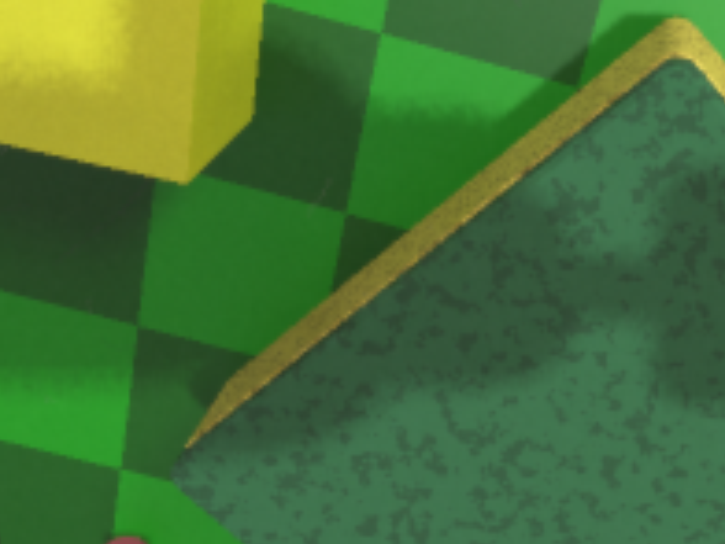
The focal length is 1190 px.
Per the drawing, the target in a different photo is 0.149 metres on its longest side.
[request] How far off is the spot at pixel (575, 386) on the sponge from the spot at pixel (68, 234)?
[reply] 0.1 metres
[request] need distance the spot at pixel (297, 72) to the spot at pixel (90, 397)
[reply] 0.081 metres
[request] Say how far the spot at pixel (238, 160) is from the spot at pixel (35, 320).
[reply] 0.054 metres
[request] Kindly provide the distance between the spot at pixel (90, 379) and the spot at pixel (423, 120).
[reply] 0.086 metres
